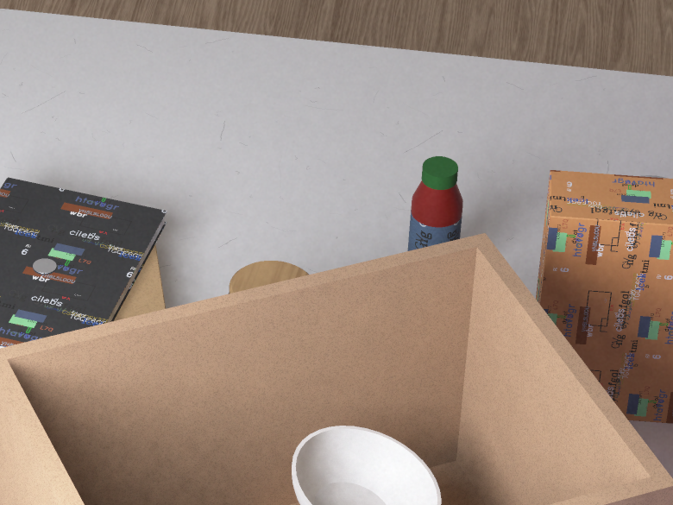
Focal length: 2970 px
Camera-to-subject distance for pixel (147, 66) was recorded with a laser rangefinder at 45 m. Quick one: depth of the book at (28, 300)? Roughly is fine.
~2.4 m.
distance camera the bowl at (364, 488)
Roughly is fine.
~2.2 m.
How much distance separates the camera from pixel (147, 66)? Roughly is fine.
45 m can't be right. It looks like about 2.8 m.
